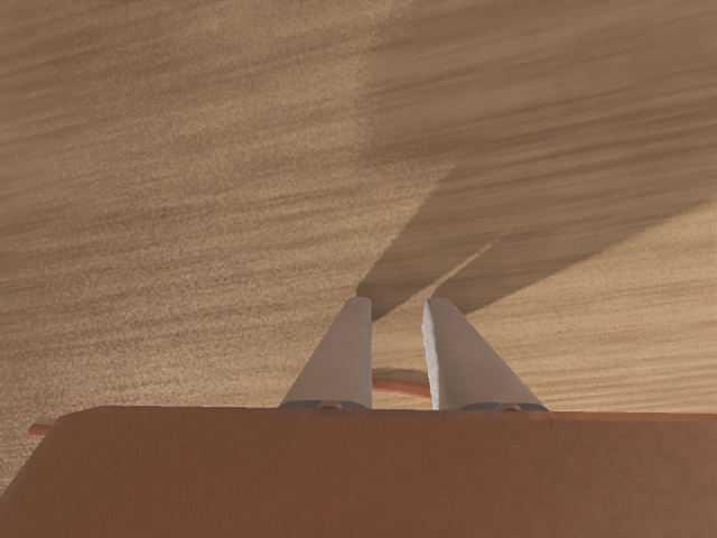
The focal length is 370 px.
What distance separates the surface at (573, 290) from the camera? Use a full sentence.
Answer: Relative to the camera, the surface at (573, 290) sits at a depth of 12 centimeters.
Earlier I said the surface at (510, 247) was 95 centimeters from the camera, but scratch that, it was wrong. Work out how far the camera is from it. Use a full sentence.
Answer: Measured from the camera, the surface at (510, 247) is 11 centimeters away.
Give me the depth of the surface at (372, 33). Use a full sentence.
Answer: The distance from the camera to the surface at (372, 33) is 8 centimeters.
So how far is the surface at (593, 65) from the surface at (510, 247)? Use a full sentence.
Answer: Going straight from the surface at (593, 65) to the surface at (510, 247) covers 5 centimeters.
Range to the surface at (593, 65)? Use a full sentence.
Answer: The z-distance from the camera to the surface at (593, 65) is 8 centimeters.
